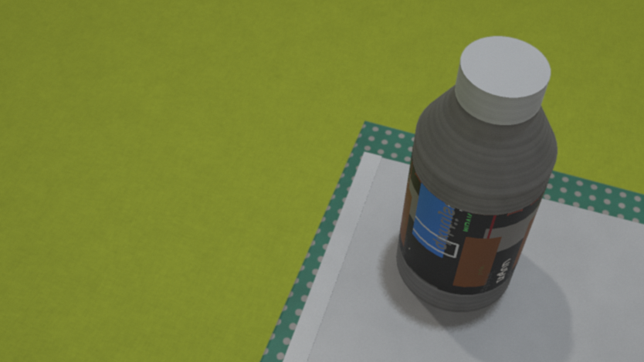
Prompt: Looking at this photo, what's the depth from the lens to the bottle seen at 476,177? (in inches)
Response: The bottle seen at 476,177 has a depth from the camera of 10.2 in.

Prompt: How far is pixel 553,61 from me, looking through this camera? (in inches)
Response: The distance between the lens and pixel 553,61 is 71.8 in.

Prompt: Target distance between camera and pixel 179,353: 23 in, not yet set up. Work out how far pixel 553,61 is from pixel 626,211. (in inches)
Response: The 3D distance between pixel 553,61 and pixel 626,211 comes to 47.4 in.

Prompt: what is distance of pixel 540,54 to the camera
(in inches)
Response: Along the camera's viewing axis, pixel 540,54 is 9.9 in out.

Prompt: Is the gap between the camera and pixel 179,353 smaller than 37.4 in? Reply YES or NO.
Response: NO

